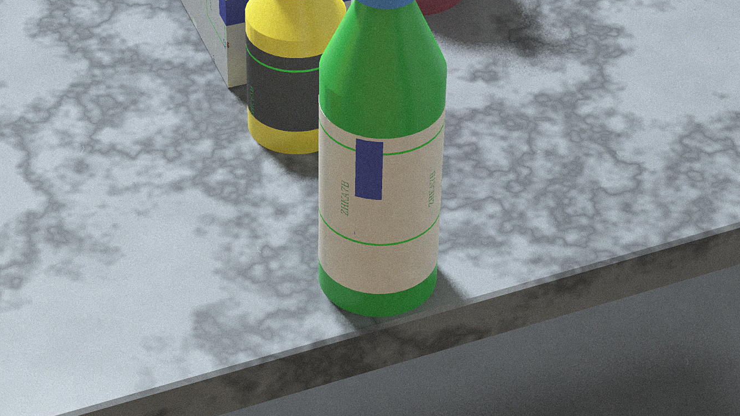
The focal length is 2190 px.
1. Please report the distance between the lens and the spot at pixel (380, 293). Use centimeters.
103 centimeters.
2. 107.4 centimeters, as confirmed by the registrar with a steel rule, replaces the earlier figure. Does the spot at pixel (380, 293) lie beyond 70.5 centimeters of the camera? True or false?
True.
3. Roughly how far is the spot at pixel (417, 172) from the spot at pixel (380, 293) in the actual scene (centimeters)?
7.5 centimeters.
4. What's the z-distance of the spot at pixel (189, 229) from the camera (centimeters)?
113.2 centimeters.
